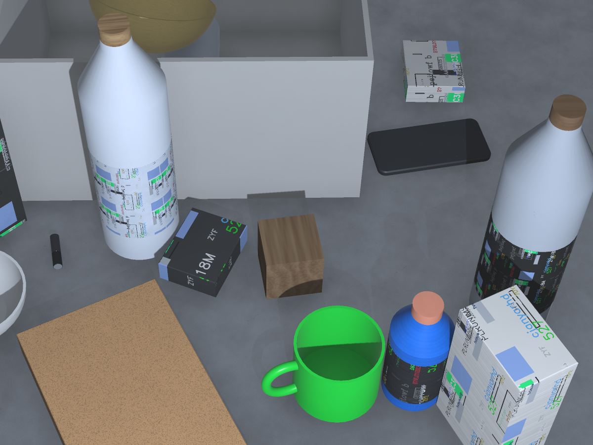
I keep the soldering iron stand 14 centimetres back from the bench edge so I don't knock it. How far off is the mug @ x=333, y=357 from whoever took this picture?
117.1 centimetres
